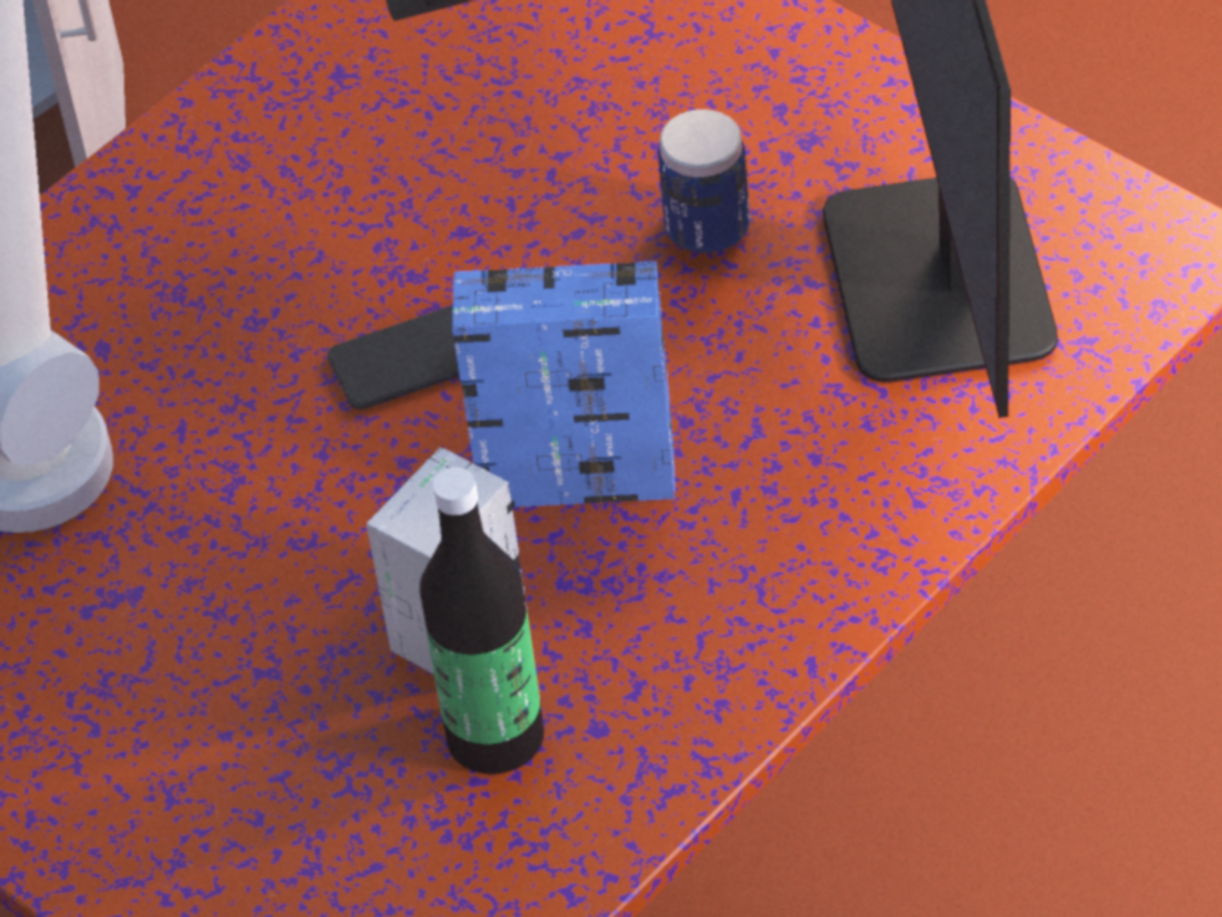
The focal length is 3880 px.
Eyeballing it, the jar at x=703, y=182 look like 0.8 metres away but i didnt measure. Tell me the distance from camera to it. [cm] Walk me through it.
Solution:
True size ≈ 7.3 cm
Endpoints: (660, 184), (747, 177)
Apparent size = √((747 - 660)² + (184 - 177)²) = 87 px
Depth = focal length × true size / apparent size = 3880 × 7.3 / 87 = 325.6 cm
